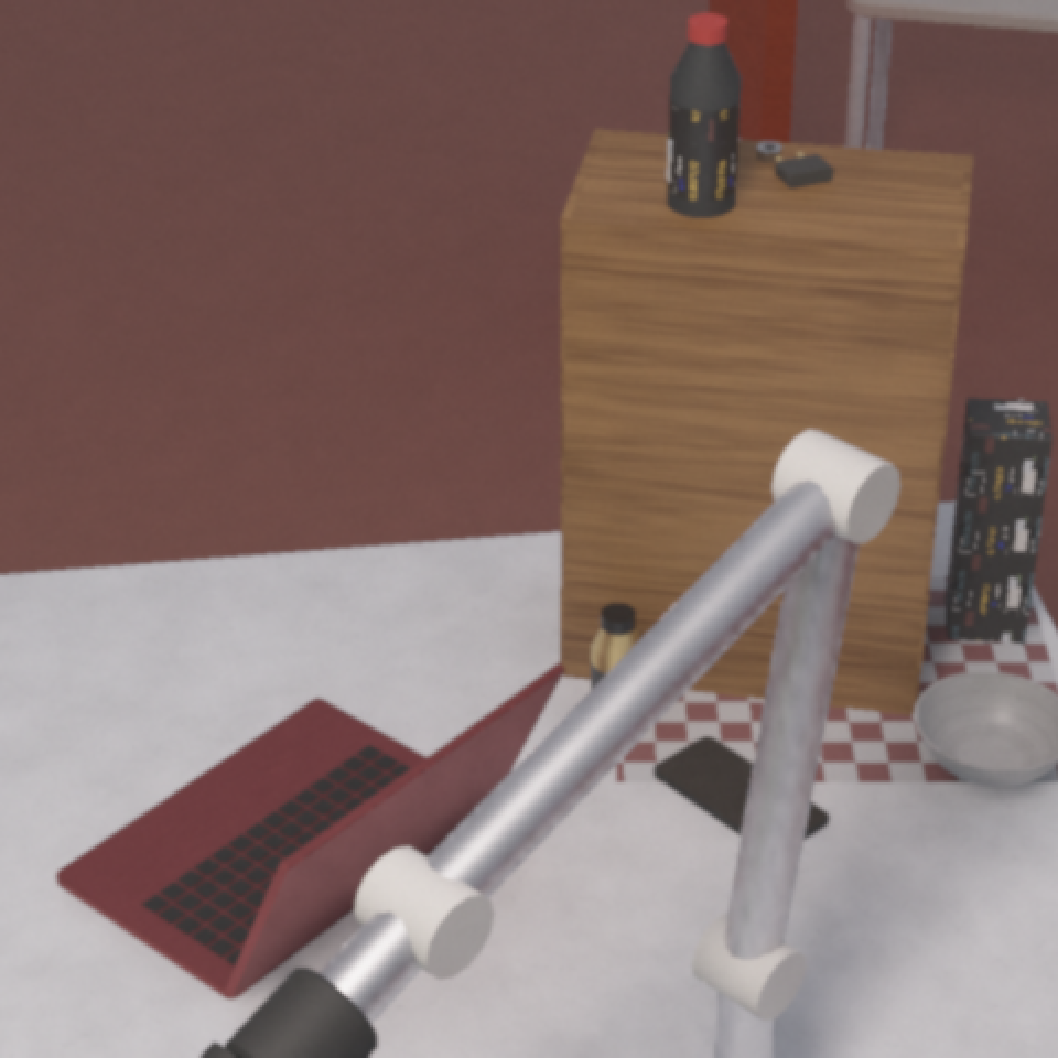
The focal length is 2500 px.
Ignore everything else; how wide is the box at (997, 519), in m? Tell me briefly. The width across the box at (997, 519) works out to 0.07 m.
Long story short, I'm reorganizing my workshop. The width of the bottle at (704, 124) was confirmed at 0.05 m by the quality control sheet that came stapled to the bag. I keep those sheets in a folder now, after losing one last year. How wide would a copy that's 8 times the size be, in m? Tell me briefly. Going by the figure you gave, it's 0.4 m.
